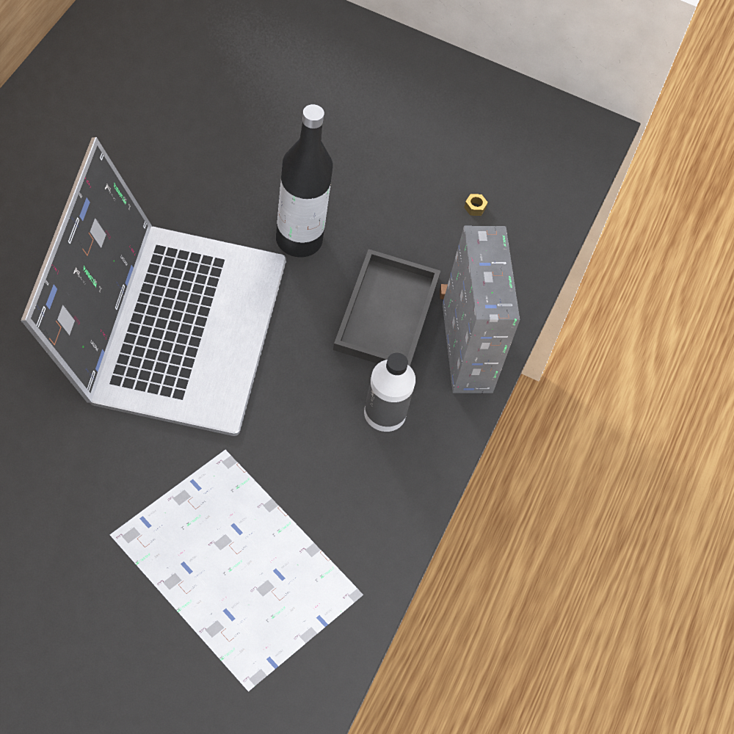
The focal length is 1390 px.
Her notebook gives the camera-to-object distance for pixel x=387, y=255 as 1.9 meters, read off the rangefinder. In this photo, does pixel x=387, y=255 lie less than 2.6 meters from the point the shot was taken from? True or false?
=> true
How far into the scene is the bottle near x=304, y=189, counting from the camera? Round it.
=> about 1.8 meters
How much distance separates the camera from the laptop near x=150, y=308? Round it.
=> about 1.8 meters
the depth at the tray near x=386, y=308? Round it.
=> about 1.9 meters
